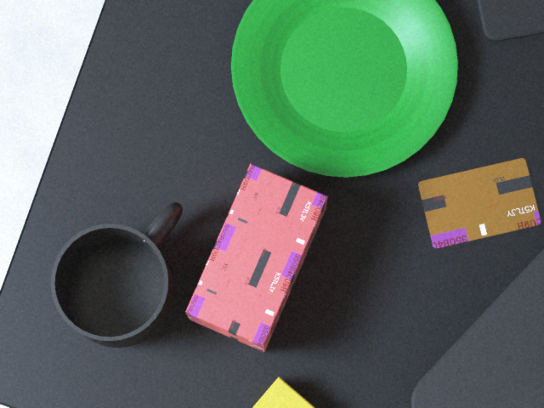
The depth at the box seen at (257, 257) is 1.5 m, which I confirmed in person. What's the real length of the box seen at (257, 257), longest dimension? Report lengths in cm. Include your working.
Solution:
Depth = 150.0 cm (your figure)
Edges: (223, 334), (290, 180)
Size in pixels = √((290 - 223)² + (334 - 180)²) = 168 px
Focal length ≈ 1960 px
True size = depth · size in pixels / focal length = 150.0 · 168 / 1960 = 12.9 cm
